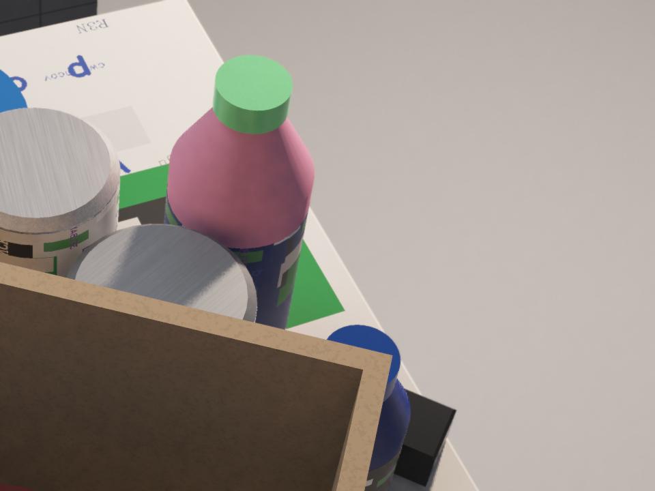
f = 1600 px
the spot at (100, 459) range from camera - 595 mm
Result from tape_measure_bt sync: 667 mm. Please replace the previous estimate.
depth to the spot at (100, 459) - 667 mm
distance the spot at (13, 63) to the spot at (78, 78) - 39 mm
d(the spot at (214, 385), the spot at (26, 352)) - 75 mm
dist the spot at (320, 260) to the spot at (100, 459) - 230 mm
